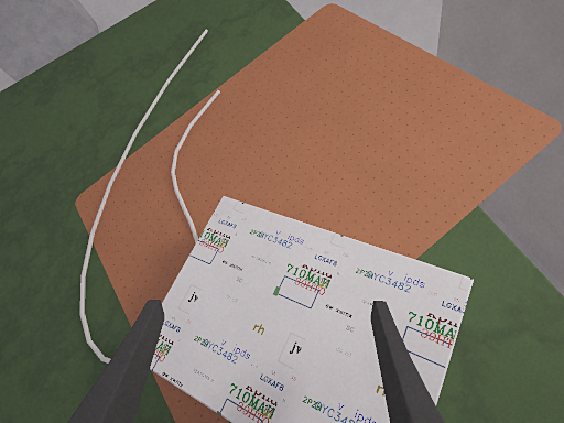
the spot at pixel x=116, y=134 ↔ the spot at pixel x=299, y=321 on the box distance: 27.9cm
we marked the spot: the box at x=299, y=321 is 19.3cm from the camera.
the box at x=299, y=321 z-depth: 19.3cm
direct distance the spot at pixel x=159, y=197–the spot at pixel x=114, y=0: 210cm
